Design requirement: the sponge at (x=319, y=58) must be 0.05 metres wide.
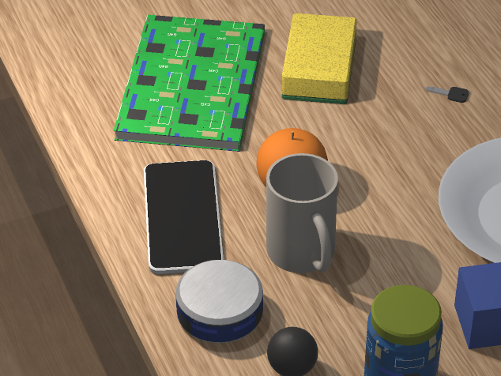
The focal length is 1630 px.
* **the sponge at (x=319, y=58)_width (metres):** 0.08
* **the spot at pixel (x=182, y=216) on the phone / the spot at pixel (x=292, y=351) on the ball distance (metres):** 0.24
